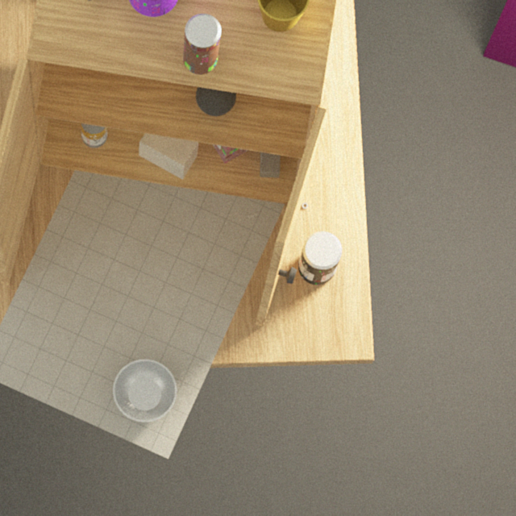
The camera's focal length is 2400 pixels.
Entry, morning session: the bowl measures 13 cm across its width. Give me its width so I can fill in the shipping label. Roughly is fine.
13 cm

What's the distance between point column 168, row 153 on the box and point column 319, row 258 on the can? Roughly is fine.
roughly 39 cm

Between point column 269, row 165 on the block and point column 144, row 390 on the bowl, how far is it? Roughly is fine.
roughly 55 cm

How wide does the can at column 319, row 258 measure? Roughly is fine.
roughly 8 cm

